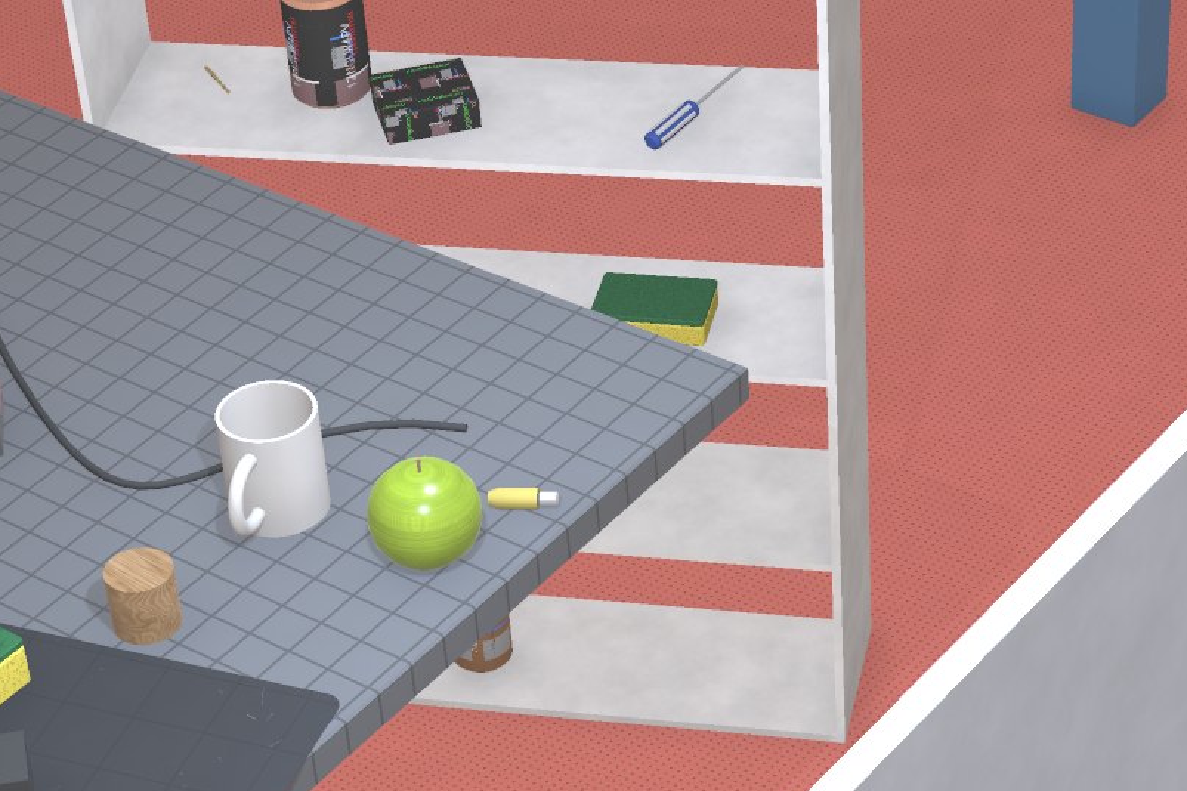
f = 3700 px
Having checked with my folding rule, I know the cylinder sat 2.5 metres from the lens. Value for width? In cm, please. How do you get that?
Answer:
Depth ≈ 250.0 cm (as stated)
Edges: (108, 602), (176, 589)
Size in pixels = √((176 − 108)² + (602 − 589)²) = 69 px
True size = depth × size in pixels / focal length = 250.0 × 69 / 3700 = 4.7 cm
